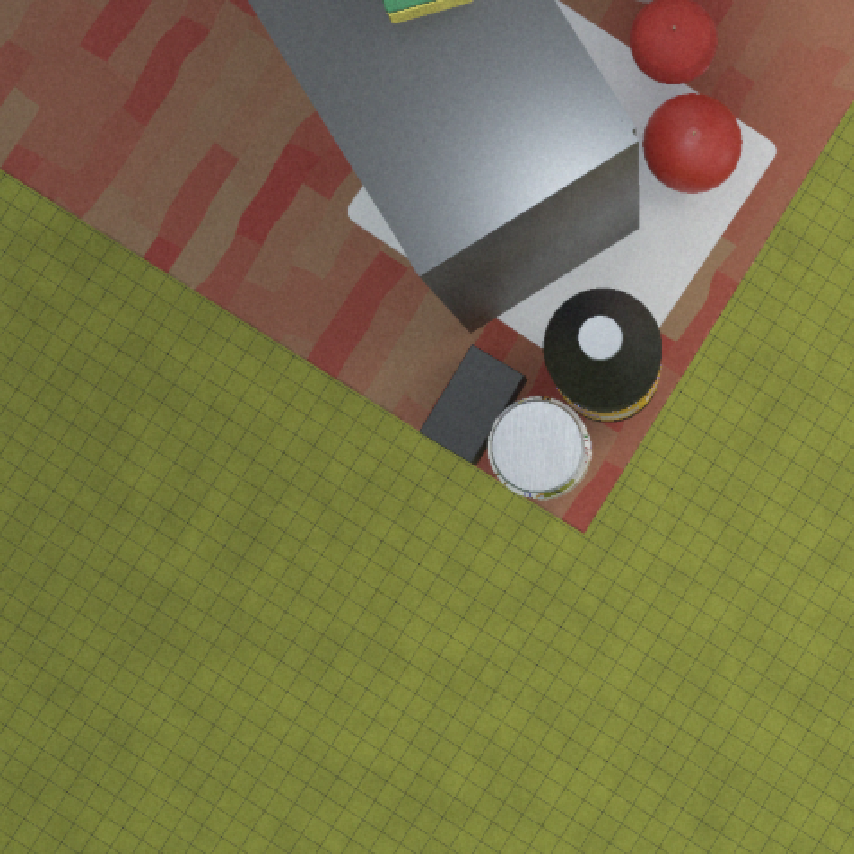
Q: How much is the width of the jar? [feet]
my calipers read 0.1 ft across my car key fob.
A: 0.3 ft
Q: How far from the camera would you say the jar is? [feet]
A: 5.4 ft
